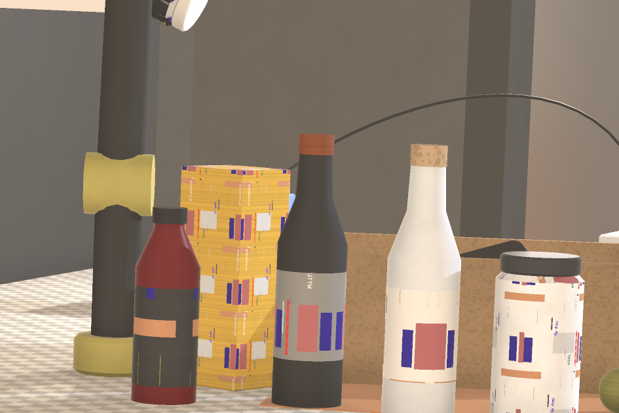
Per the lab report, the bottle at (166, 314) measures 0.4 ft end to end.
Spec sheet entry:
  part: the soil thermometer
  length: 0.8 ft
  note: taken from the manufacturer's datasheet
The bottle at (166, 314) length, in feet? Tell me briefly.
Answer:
The overall length of the bottle at (166, 314) works out to 0.4 ft.
